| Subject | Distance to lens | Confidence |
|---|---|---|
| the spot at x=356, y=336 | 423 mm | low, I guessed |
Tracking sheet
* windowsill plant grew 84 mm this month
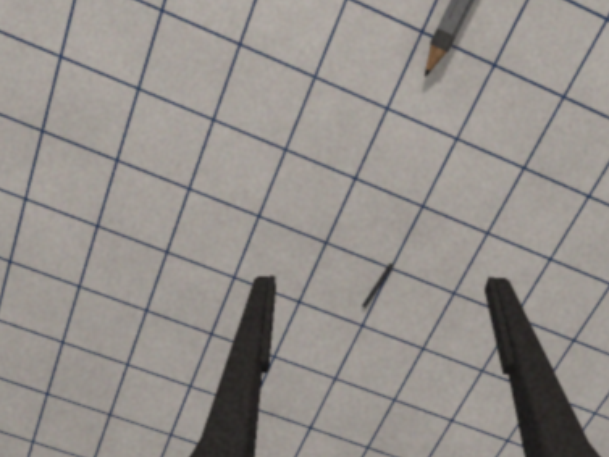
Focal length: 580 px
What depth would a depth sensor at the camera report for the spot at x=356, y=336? 353 mm
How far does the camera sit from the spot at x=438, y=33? 284 mm
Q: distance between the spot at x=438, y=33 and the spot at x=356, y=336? 180 mm
